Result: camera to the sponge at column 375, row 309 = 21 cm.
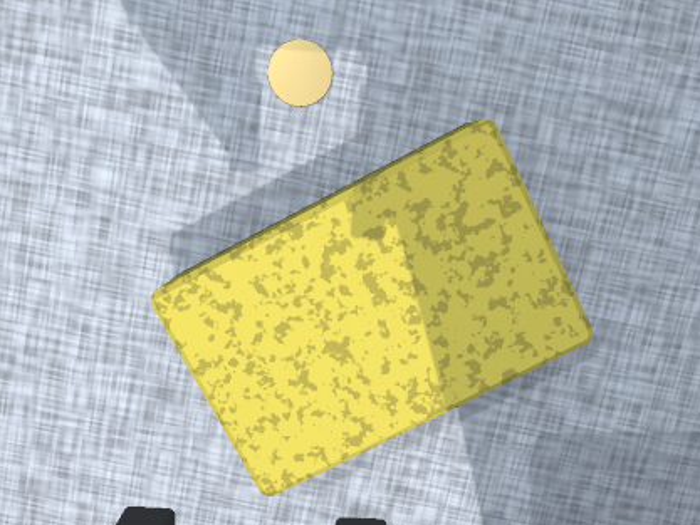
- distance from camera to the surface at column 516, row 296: 20.9 cm
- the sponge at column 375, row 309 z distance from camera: 21 cm
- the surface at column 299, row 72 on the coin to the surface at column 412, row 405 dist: 10.3 cm
